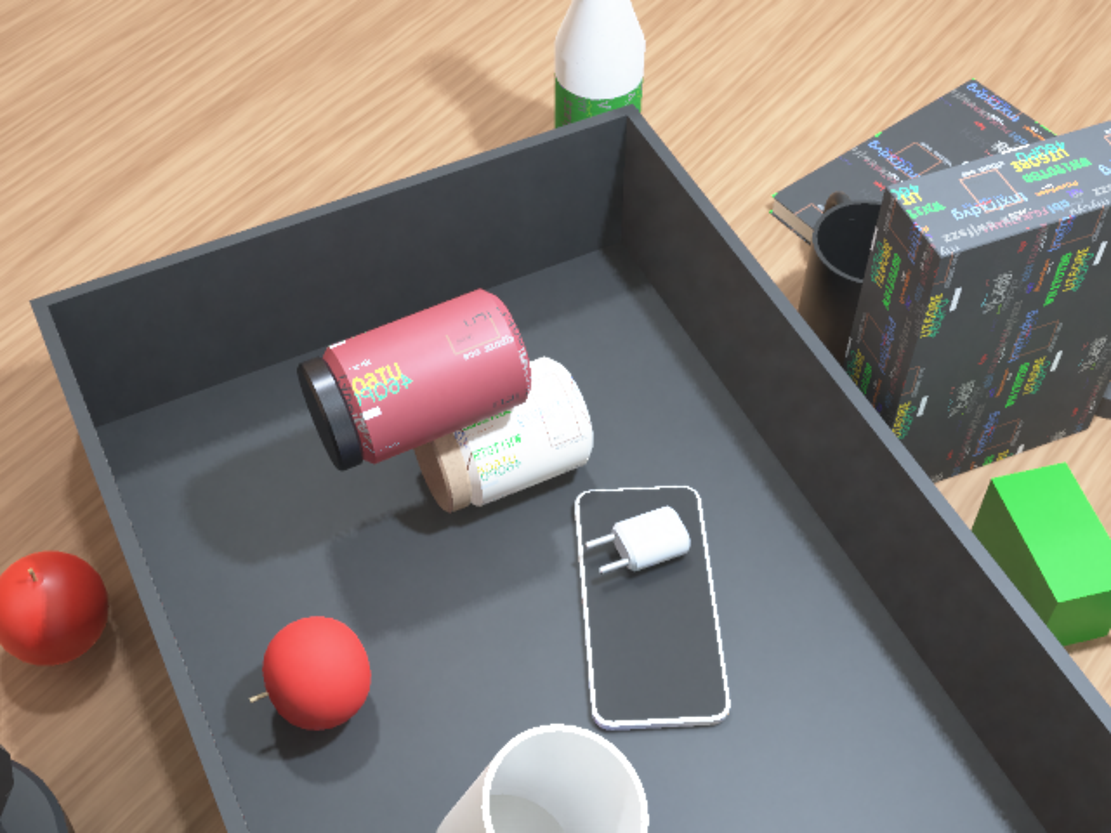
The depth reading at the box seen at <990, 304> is 820 mm.
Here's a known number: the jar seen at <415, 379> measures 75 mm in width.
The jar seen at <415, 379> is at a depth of 904 mm.
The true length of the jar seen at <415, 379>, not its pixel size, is 134 mm.
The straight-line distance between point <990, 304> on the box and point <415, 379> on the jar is 343 mm.
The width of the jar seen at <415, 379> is 75 mm.
